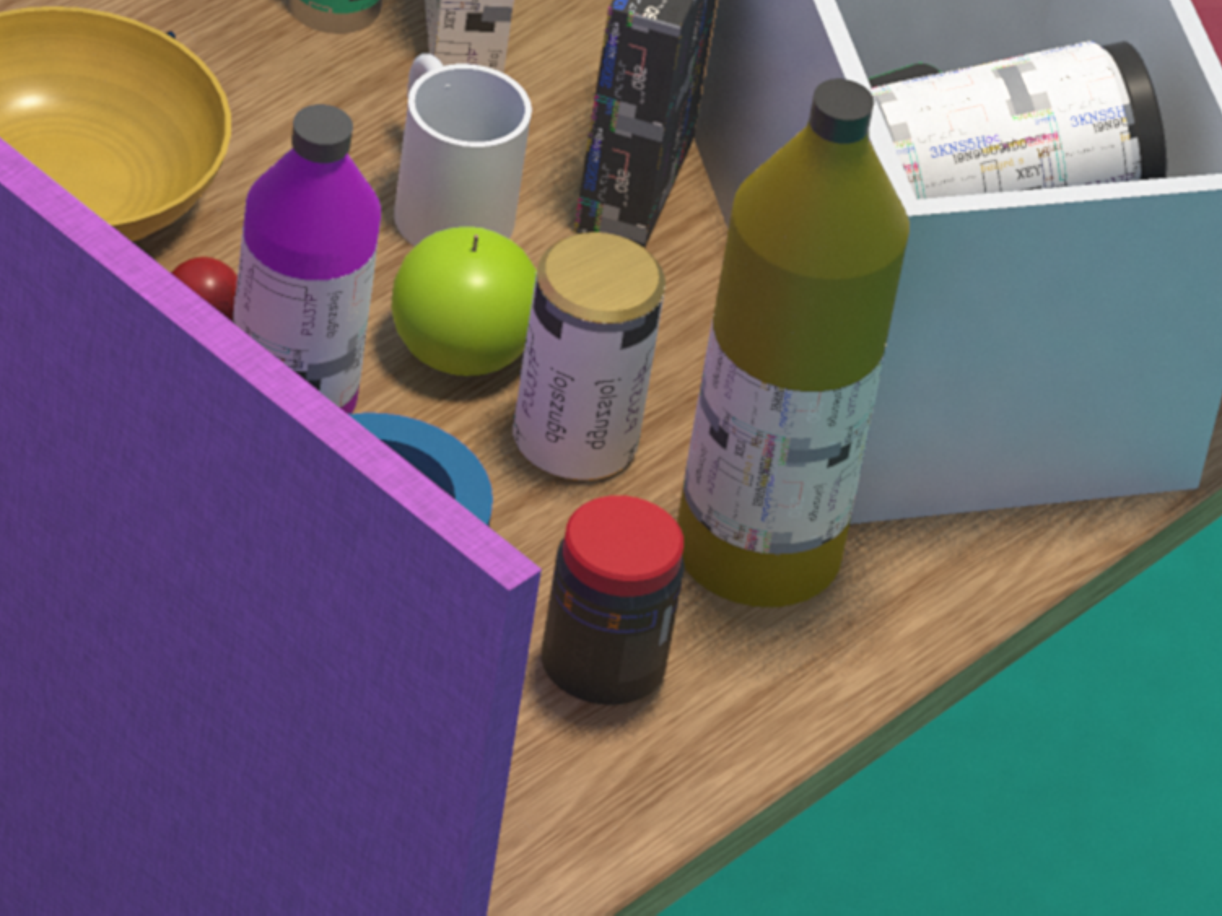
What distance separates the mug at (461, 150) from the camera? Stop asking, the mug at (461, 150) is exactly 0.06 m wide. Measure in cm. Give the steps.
Real size = 6.0 cm (as stated)
Opposite edges: (402, 147), (522, 160)
Apparent size = sqrt((522 - 402)^2 + (160 - 147)^2) = 121 px
Focal length ≈ 6130 px
Depth = focal length * real size / apparent size = 6130 * 6.0 / 121 = 304.0 cm
